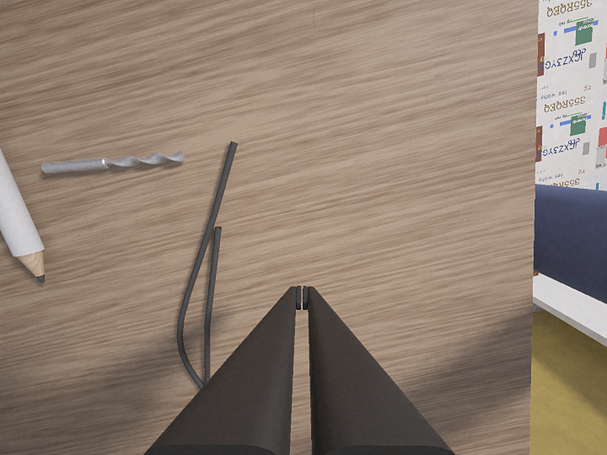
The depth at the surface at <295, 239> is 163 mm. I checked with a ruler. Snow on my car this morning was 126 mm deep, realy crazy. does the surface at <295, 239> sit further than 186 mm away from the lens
no
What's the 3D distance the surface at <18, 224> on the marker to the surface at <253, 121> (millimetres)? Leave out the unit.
153
